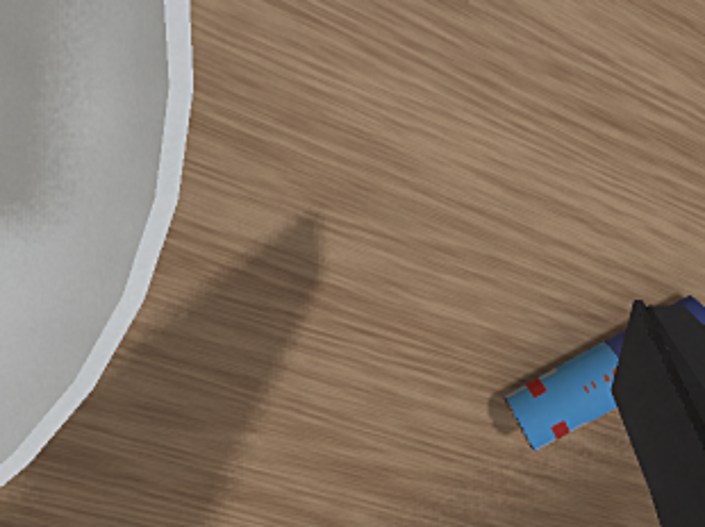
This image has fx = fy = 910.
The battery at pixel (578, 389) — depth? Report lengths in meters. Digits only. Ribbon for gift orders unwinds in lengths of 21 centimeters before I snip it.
0.209

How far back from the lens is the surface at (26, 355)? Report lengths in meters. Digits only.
0.138

